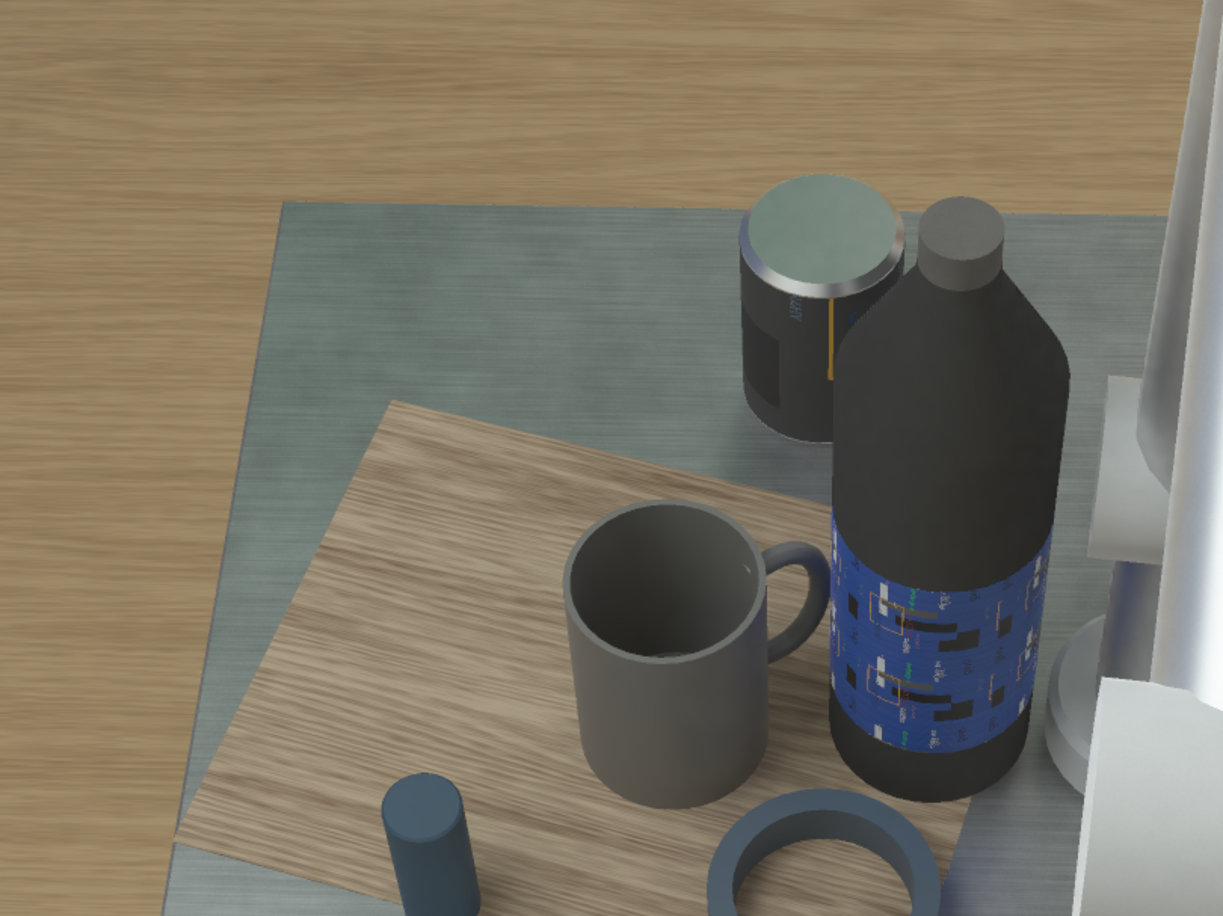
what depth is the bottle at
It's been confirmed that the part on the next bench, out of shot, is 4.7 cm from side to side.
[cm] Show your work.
Physical span ≈ 8.5 cm
Edges: (833, 497), (1055, 501)
Span in pixels = sqrt((1055 - 833)^2 + (501 - 497)^2) = 222 px
Focal length ≈ 2840 px
Depth = focal length * physical span / span in pixels = 2840 * 8.5 / 222 = 108.7 cm
